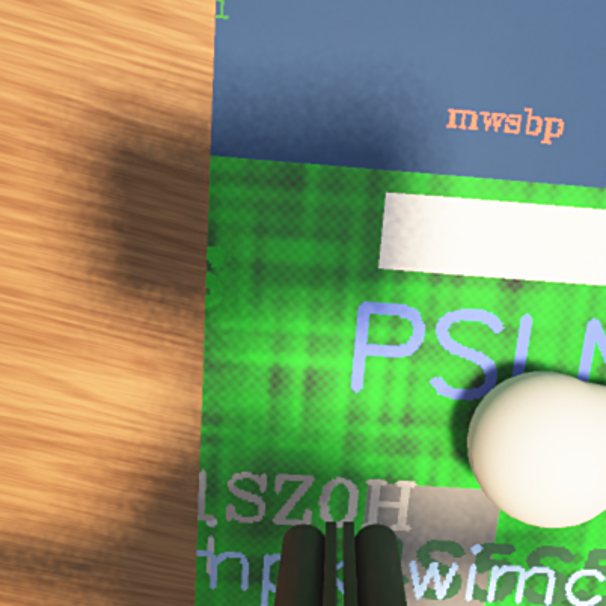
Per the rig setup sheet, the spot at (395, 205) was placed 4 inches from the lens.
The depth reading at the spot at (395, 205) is 4 inches.
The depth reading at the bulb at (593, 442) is 3 inches.
